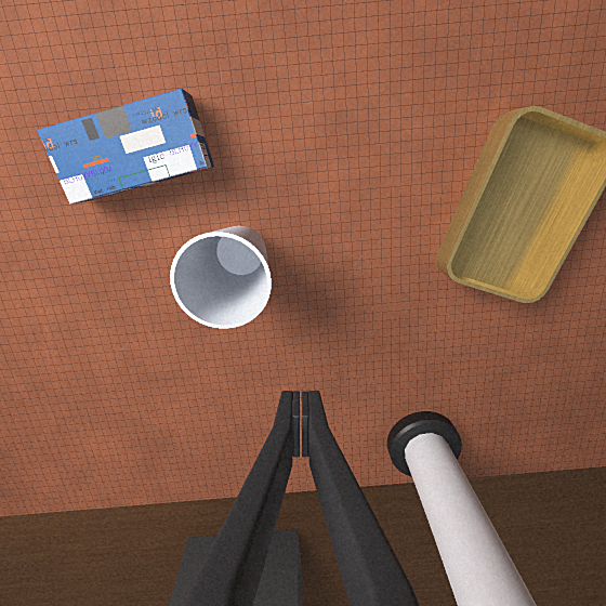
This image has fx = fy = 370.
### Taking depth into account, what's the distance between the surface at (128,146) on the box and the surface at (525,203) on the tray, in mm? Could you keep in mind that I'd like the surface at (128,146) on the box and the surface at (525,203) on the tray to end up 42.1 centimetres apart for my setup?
386mm

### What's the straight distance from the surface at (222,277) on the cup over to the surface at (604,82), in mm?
406mm

